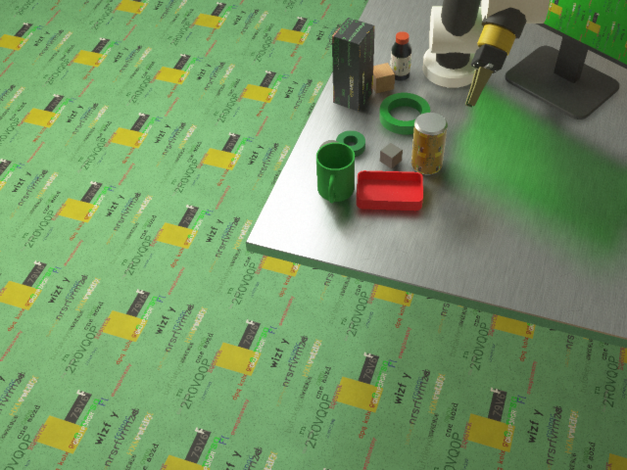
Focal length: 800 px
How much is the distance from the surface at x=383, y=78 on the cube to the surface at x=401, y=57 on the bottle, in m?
Roughly 0.06 m
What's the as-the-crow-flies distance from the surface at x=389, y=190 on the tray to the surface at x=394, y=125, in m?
Roughly 0.18 m
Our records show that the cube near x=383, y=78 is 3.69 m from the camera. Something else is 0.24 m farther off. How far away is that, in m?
3.93 m
